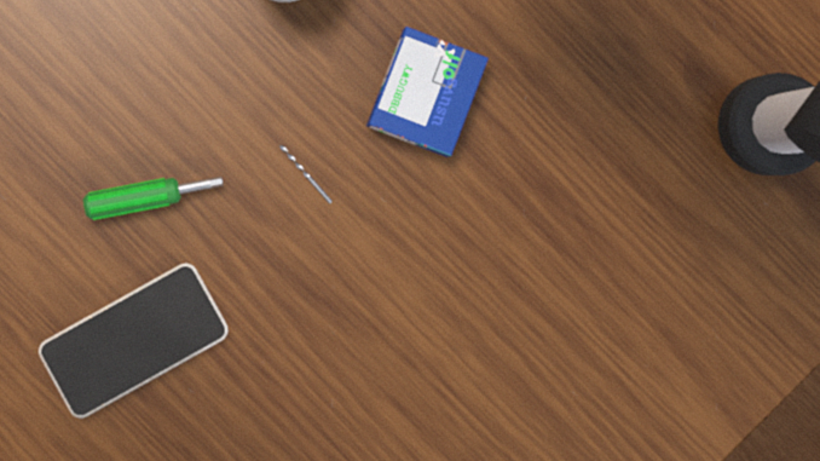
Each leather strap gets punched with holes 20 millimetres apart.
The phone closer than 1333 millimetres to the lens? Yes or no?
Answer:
yes
